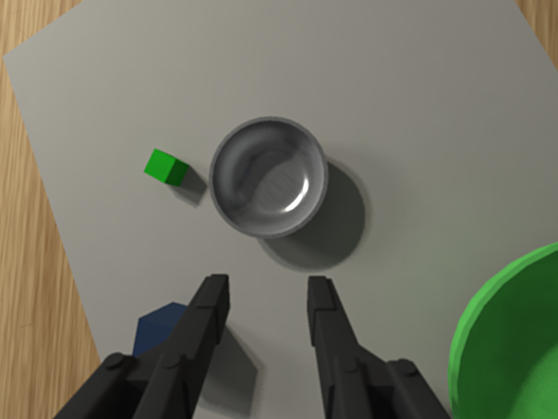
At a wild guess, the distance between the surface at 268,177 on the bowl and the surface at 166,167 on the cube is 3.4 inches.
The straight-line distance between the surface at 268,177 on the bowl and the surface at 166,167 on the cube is 3.2 inches.
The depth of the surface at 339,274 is 8.2 inches.
